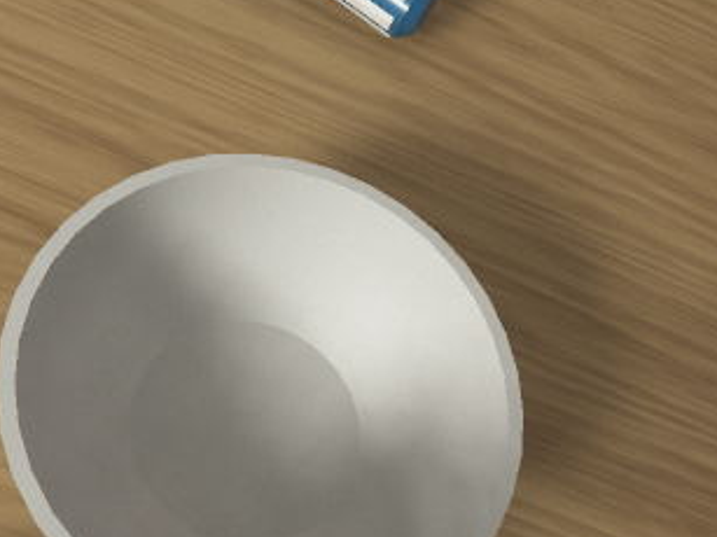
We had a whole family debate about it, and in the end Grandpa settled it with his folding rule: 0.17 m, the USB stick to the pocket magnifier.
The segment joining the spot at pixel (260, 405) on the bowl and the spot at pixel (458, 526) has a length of 0.049 m.
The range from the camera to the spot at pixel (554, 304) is 0.215 m.
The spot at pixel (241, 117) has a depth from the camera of 0.214 m.
